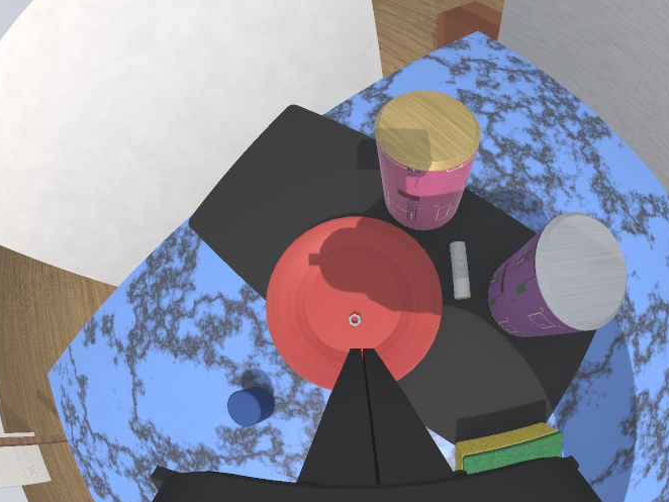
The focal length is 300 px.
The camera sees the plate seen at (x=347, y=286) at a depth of 26.6 centimetres.
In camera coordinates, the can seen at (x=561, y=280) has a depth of 13 centimetres.
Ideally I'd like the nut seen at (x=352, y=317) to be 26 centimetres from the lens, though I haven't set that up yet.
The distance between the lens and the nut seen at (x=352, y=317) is 25.3 centimetres.
